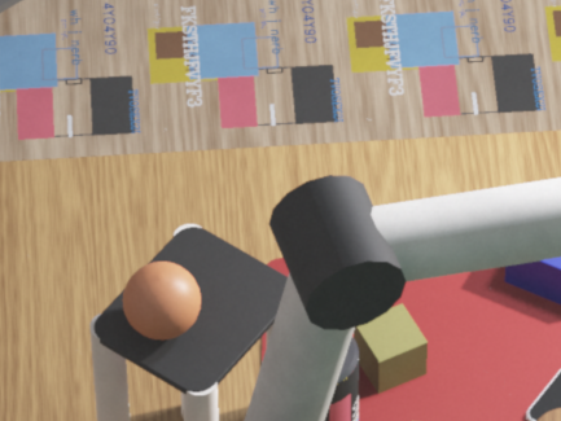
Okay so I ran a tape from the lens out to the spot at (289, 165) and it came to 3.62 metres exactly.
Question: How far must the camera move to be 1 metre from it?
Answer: 2.62 metres.

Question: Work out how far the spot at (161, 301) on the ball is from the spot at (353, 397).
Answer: 0.3 metres.

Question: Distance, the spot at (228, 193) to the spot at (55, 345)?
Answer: 0.23 metres.

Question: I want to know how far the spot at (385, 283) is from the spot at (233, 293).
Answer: 0.41 metres.

